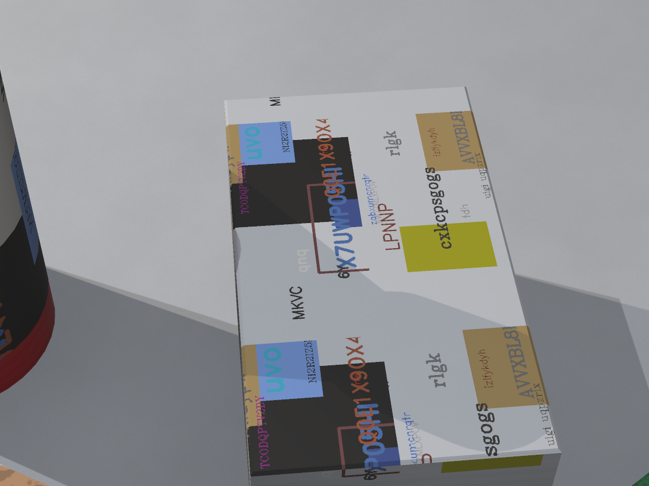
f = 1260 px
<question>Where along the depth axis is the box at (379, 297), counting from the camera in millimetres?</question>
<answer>316 mm</answer>
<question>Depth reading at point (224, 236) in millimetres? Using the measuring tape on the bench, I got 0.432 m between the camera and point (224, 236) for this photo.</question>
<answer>432 mm</answer>
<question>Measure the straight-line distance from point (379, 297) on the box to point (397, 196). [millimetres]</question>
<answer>36 mm</answer>
